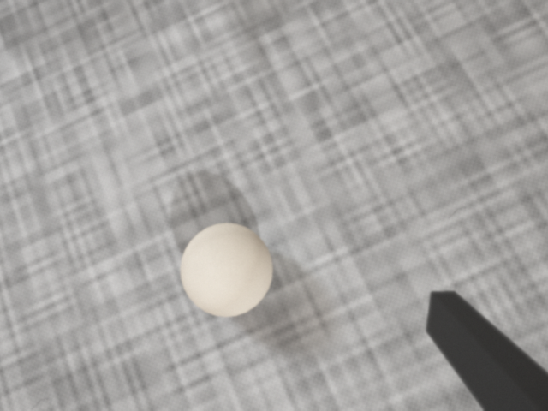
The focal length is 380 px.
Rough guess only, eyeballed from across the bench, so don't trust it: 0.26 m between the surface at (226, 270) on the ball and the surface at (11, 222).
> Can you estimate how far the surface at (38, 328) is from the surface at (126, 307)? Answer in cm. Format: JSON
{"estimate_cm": 5}
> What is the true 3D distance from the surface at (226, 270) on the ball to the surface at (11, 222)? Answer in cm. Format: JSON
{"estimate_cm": 14.1}
